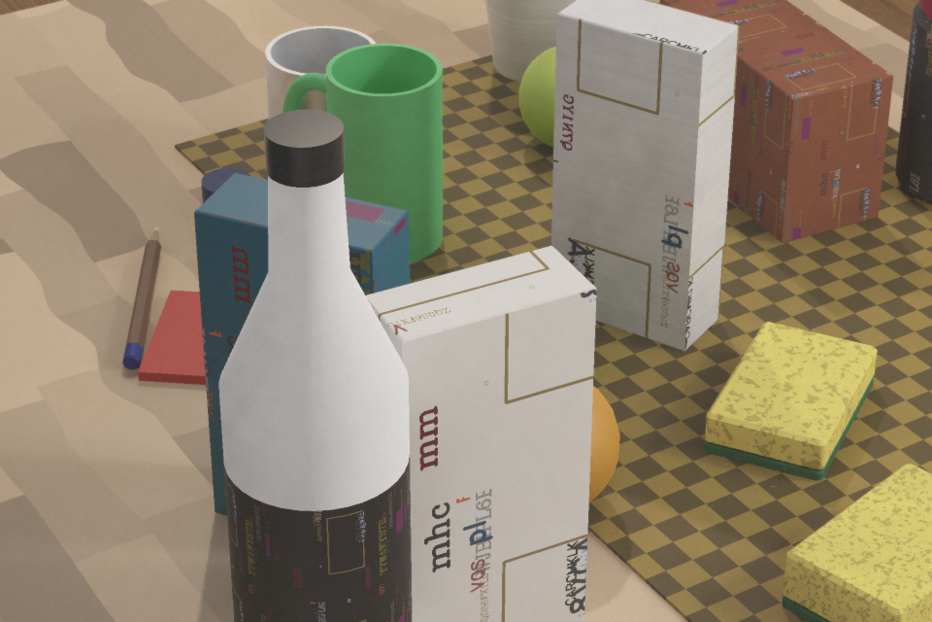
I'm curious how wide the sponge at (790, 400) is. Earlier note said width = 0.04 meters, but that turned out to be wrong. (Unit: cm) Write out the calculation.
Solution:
Depth ≈ 123.9 cm
Opposite edges: (726, 383), (855, 416)
Apparent size = √((855 - 726)² + (416 - 383)²) = 133 px
Focal length ≈ 2390 px
Real size = depth · apparent size / focal length = 123.9 · 133 / 2390 = 6.9 cm
